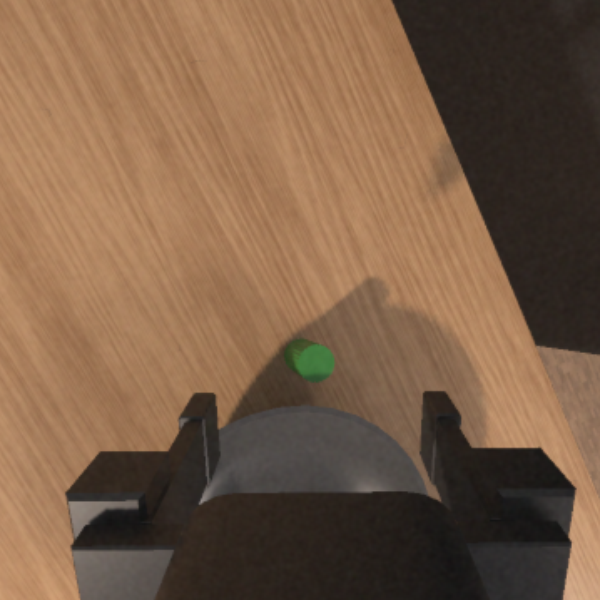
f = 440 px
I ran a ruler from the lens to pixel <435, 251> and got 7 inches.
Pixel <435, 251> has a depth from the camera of 7 inches.
